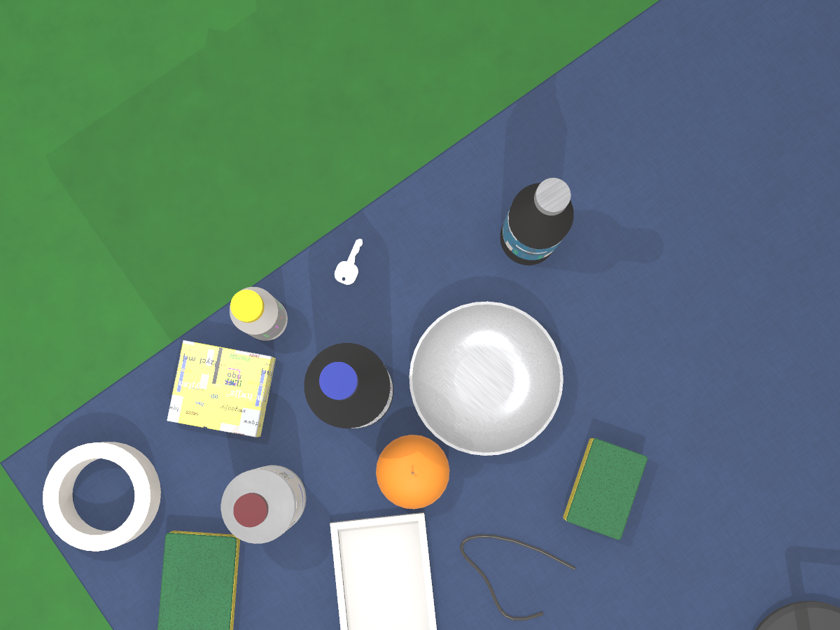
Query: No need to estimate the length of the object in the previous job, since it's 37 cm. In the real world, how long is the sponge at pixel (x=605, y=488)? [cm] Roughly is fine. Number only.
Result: 9
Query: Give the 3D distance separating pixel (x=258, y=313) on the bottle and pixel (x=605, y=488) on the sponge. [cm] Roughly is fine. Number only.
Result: 39
